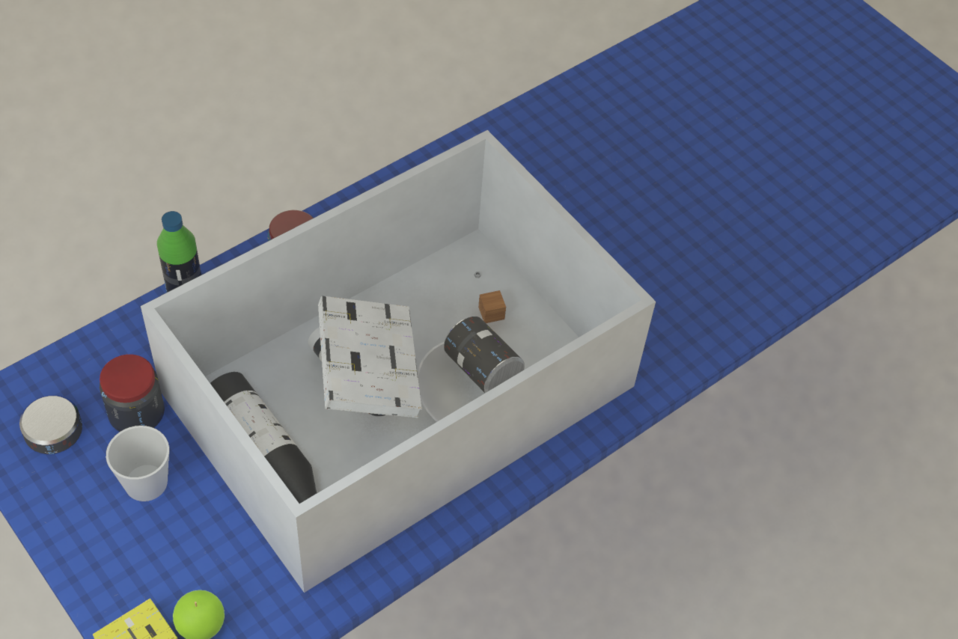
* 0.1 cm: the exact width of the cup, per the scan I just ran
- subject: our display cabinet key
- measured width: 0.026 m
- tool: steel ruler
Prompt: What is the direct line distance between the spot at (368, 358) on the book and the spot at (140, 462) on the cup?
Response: About 0.4 m

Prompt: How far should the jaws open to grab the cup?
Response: I think there's been a mix-up: it looks like 0.1 m, not 0.1 cm.

